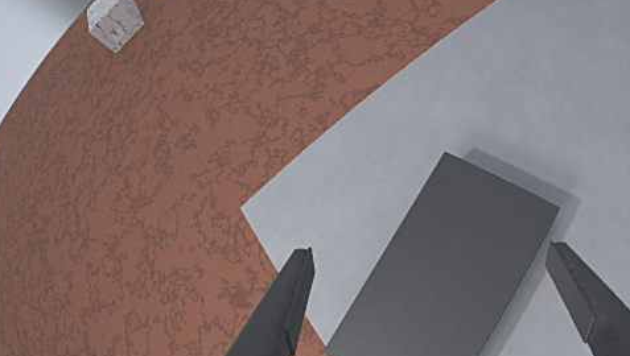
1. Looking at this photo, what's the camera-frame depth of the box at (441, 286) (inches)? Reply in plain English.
The box at (441, 286) is at a depth of 14.3 inches.
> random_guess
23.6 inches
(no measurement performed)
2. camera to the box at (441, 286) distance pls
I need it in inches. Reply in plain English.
The distance between the lens and the box at (441, 286) is 14.3 inches.
